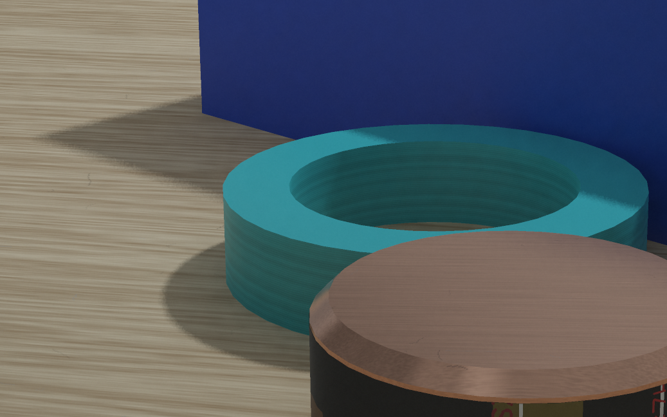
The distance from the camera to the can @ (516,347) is 352 millimeters.
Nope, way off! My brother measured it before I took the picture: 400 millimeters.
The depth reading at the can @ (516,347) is 400 millimeters.
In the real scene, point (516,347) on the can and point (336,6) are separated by 279 millimeters, point to point.
